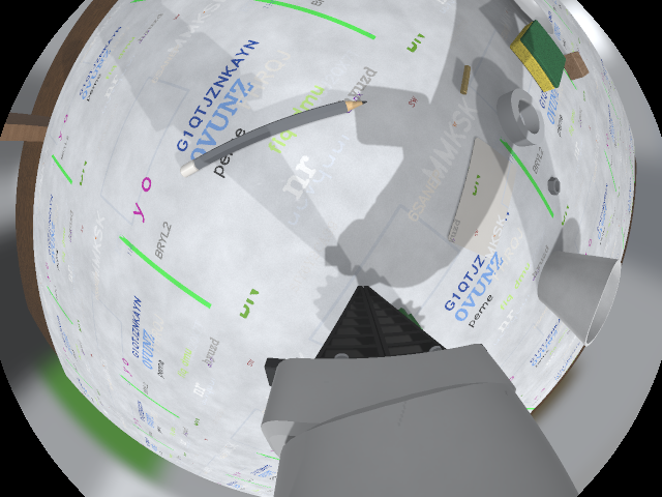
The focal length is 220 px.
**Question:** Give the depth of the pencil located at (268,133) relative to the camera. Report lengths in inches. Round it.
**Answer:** 5 inches

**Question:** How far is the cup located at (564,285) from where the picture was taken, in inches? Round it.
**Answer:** 5 inches

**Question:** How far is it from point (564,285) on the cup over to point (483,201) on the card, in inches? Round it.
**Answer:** 5 inches

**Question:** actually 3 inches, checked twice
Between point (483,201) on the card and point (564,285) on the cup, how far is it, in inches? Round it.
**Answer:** 3 inches

